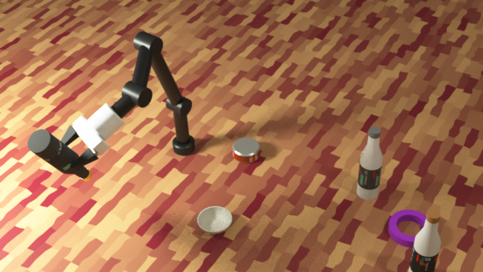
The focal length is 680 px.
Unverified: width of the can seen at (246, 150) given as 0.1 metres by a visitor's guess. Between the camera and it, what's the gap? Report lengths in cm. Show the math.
Real size ≈ 8.3 cm
Edge pixels: (232, 150), (260, 150)
Size in the image = 260 - 232 = 28 px
Distance from the camera = focal length · real size / size in the image = 680 · 8.3 / 28 = 201.6 cm
